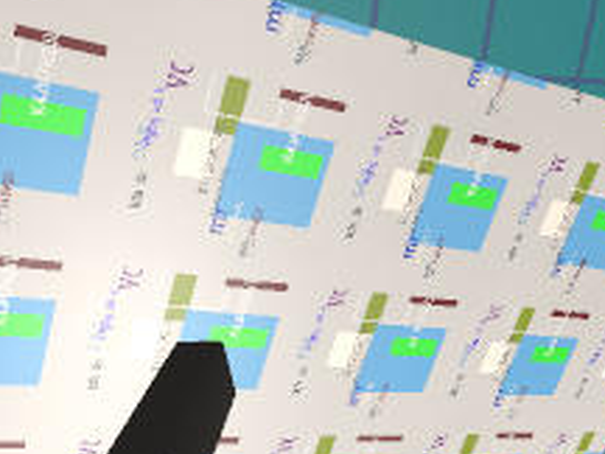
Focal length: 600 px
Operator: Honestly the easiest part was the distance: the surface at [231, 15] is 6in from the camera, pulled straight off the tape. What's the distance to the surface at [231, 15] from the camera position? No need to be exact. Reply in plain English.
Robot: That's 6in.
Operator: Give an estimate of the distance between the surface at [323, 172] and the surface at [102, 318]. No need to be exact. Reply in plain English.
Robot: I get 3in.
